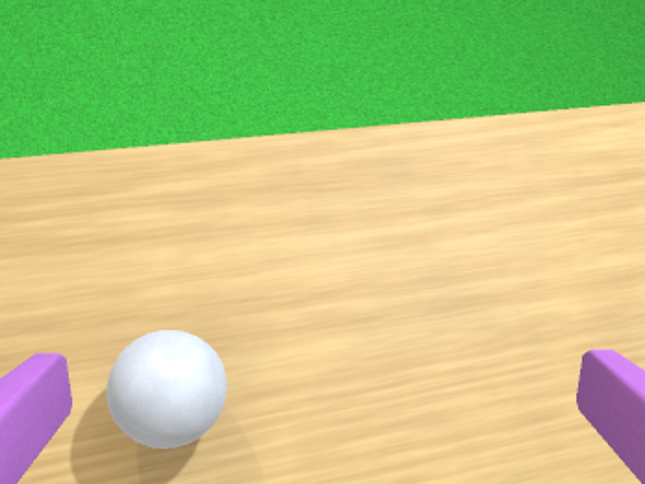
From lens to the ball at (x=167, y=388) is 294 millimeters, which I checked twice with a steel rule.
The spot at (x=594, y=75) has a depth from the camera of 1776 millimeters.
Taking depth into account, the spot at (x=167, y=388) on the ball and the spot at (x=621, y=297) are 347 millimeters apart.
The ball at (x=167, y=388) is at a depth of 294 millimeters.
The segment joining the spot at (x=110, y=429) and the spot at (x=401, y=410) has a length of 185 millimeters.
